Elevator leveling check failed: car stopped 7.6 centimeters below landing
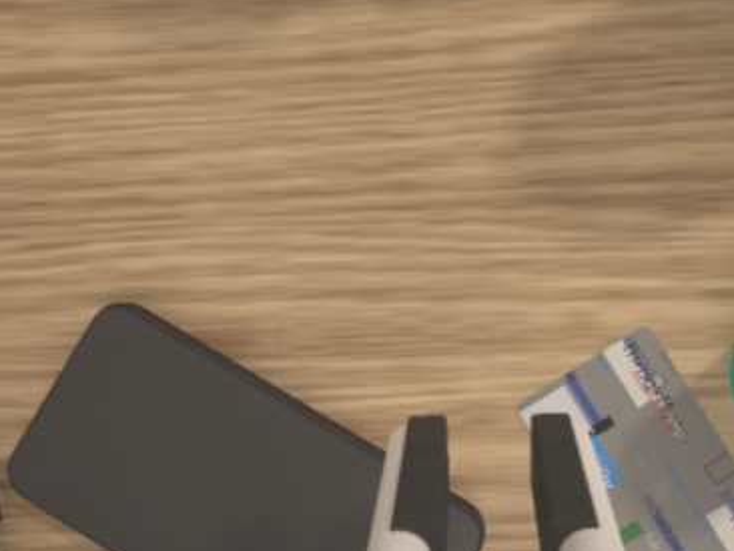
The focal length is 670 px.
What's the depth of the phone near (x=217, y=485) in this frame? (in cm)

24 centimeters

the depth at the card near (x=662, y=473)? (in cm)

22.1 centimeters

